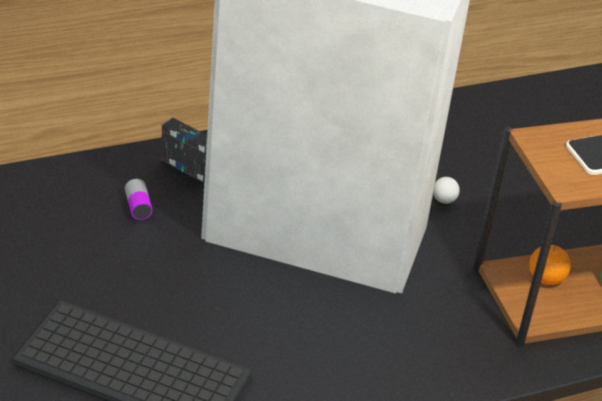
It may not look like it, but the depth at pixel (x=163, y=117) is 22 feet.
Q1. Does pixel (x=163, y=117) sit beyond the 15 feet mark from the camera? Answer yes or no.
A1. Yes.

